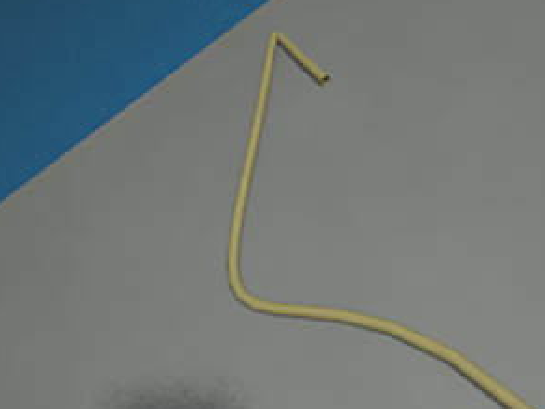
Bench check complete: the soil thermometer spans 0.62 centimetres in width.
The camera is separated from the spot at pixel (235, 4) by 189.5 centimetres.
